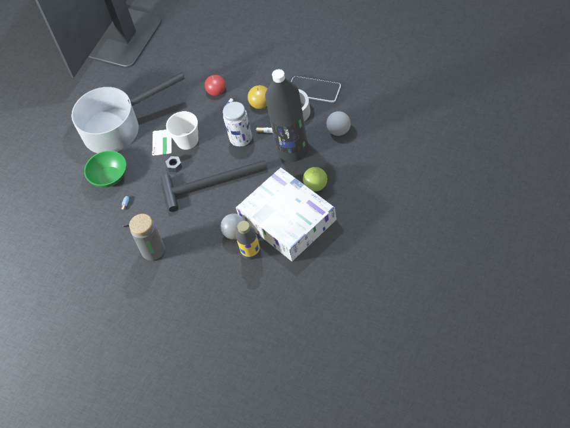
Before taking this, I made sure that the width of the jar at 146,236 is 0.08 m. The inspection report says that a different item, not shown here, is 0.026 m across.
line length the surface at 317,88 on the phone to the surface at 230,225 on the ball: 0.7 m.
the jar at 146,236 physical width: 0.08 m.
